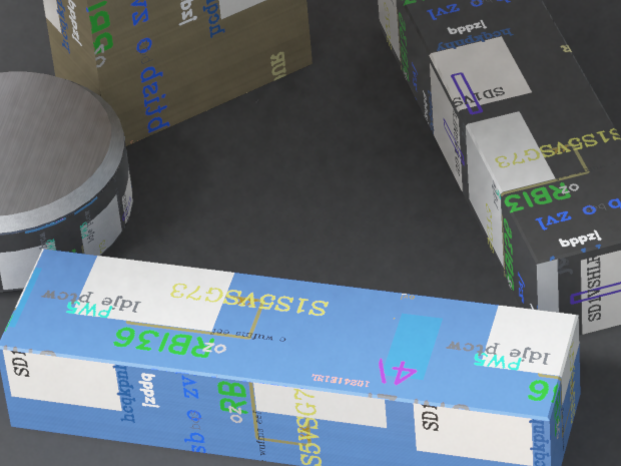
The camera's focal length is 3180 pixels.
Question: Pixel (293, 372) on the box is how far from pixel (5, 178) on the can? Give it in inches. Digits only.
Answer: 5.6

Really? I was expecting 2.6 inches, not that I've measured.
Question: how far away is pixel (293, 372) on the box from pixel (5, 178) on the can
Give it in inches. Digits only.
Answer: 5.6

